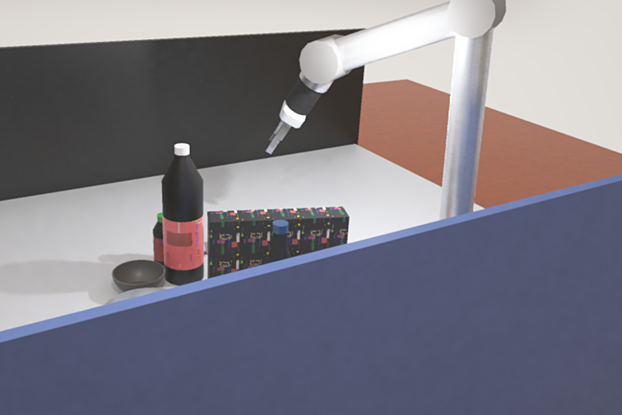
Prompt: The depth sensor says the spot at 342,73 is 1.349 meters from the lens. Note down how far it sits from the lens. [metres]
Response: 1.349 meters

